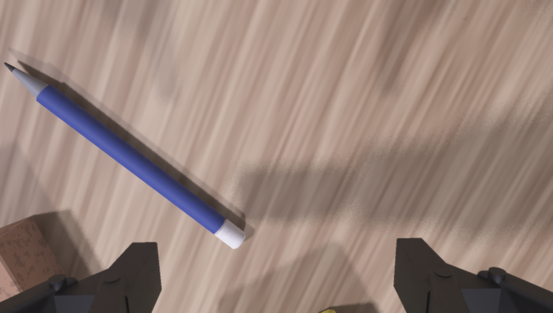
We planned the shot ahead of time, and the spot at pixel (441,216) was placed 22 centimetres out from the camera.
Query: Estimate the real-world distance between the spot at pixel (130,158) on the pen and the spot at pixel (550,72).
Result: 20.3 centimetres.
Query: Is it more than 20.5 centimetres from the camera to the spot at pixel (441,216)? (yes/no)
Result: Yes.
